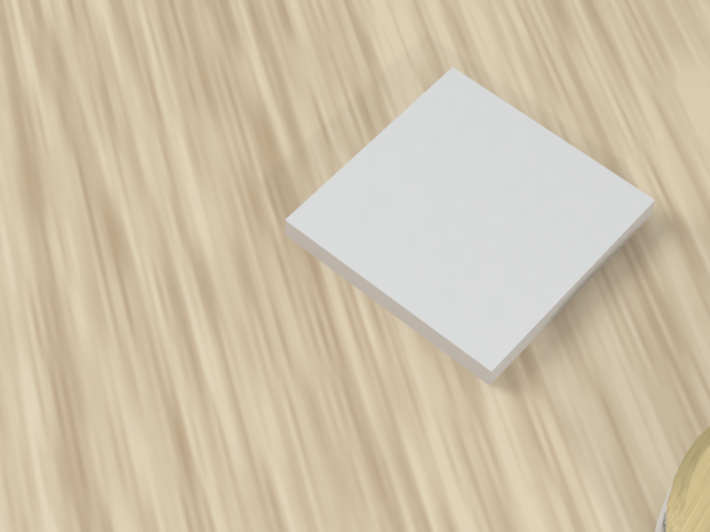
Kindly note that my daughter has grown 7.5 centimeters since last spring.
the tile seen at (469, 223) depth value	49.8 centimeters
